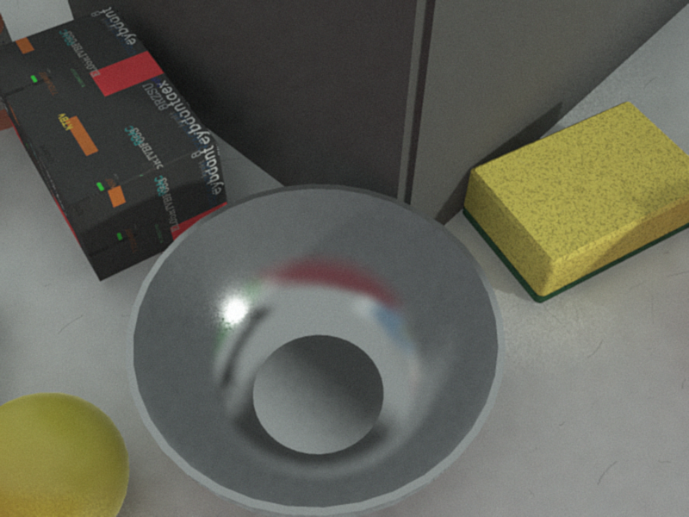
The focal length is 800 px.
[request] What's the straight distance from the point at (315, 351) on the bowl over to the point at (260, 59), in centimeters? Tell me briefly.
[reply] It comes to 14.6 centimetres.
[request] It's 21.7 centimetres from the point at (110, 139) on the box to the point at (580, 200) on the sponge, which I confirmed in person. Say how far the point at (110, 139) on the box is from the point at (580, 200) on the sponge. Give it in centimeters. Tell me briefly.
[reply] It's 21.7 centimetres.
